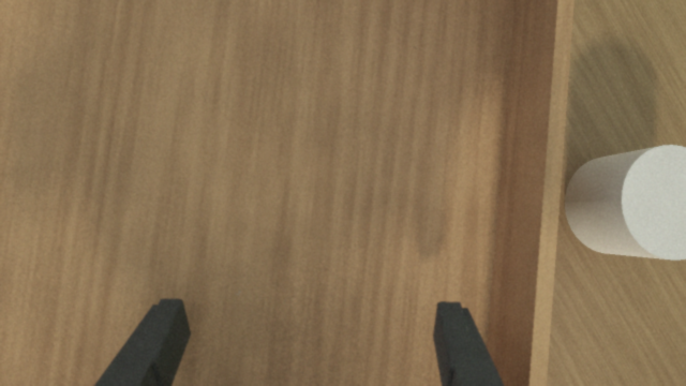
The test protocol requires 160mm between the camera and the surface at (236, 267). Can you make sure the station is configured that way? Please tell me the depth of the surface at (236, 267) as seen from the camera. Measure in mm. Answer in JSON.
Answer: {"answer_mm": 119}
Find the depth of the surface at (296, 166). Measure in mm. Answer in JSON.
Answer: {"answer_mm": 123}
